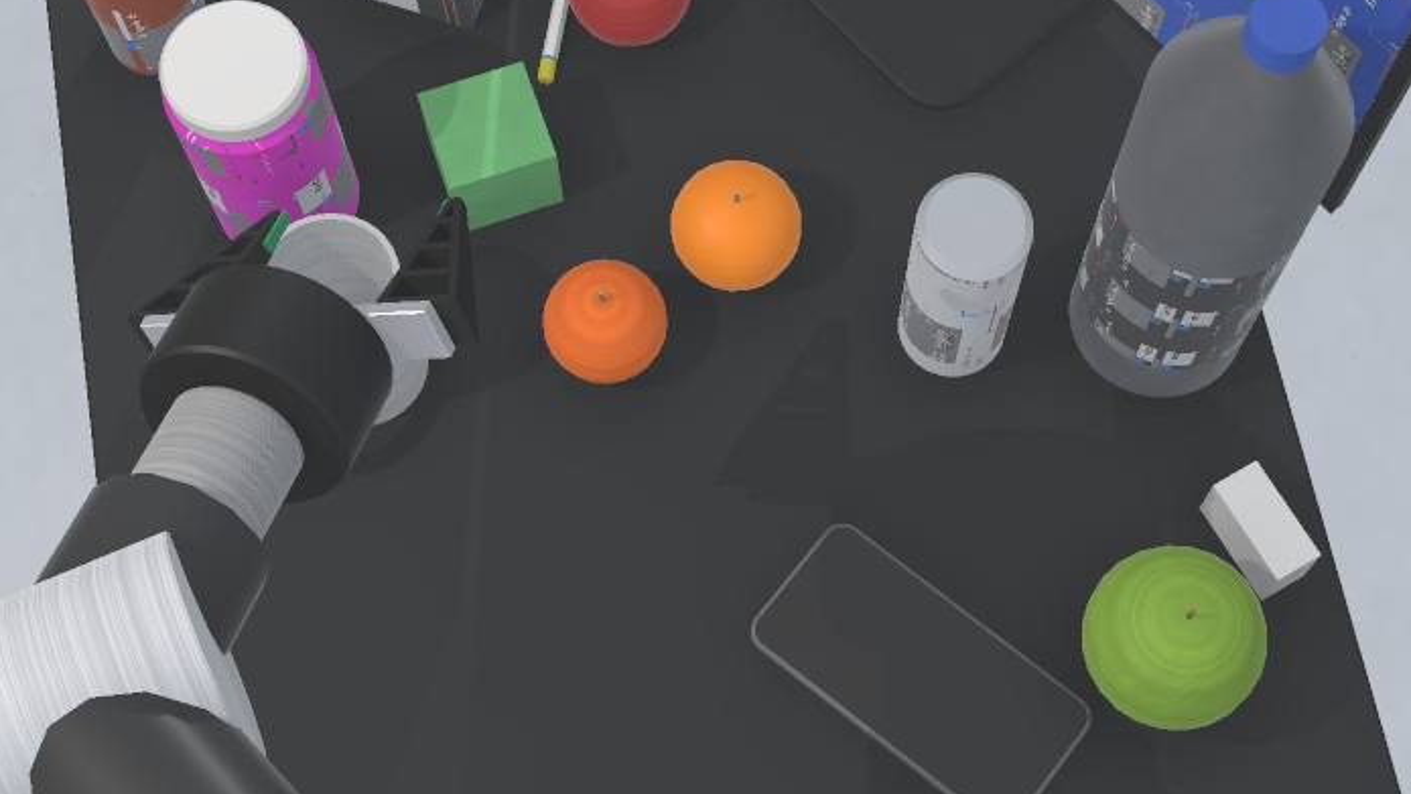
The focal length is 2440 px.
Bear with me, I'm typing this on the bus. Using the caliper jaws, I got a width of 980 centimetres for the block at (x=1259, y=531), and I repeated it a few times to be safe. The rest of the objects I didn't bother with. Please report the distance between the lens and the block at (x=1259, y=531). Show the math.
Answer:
980 centimetres can't be right, so I'll go by the picture.
Real span ≈ 3.6 cm
Endpoints: (1228, 550), (1289, 510)
Span in the image = √((1289 - 1228)² + (550 - 510)²) = 73 px
Depth = focal length × real span / span in the image = 2440 × 3.6 / 73 = 120.3 cm
